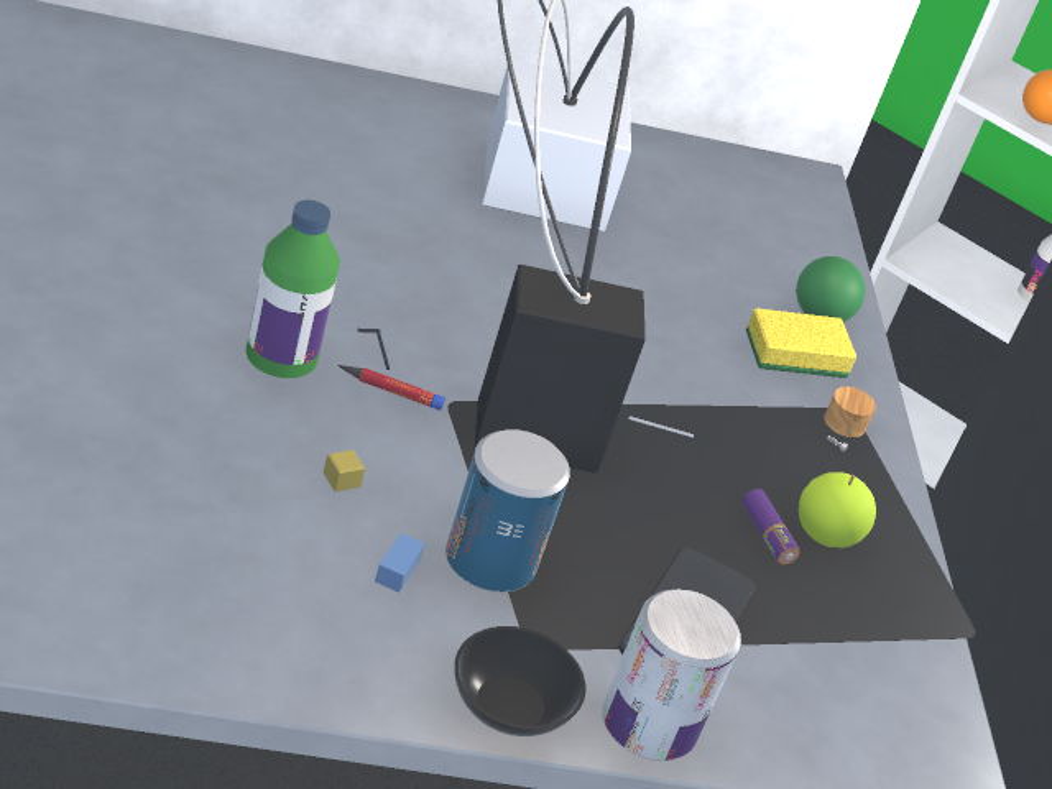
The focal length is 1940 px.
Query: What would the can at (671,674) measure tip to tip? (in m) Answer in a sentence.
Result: The span of the can at (671,674) along its longest direction is 0.13 metres.
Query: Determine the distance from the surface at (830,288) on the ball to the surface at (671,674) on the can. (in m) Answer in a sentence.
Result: The 3D distance between the surface at (830,288) on the ball and the surface at (671,674) on the can comes to 0.61 metres.
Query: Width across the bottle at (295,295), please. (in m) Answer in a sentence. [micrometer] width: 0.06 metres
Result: Edge to edge, the bottle at (295,295) spans 0.06 metres.
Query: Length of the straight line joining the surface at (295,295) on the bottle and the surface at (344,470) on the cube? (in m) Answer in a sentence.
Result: Going straight from the surface at (295,295) on the bottle to the surface at (344,470) on the cube covers 0.16 metres.
